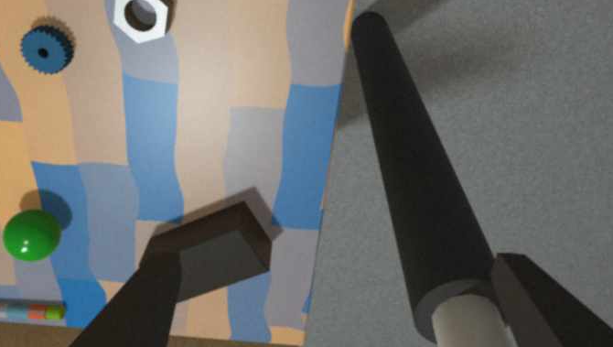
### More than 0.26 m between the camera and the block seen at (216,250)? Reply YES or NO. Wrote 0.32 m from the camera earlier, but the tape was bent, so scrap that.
YES

